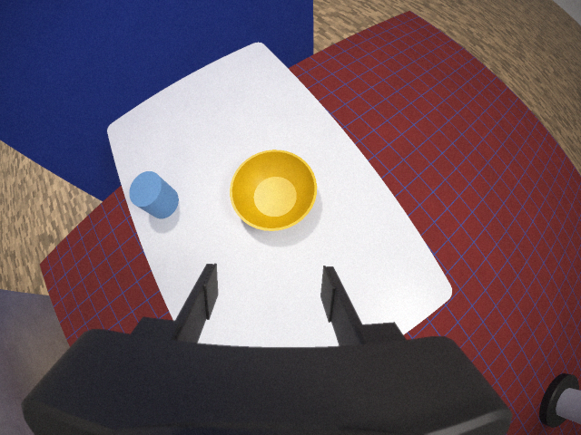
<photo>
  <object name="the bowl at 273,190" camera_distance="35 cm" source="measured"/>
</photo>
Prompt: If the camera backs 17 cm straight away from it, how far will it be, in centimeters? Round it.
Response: 52

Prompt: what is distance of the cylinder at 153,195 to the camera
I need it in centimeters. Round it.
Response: 30

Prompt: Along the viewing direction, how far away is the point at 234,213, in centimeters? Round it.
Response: 35

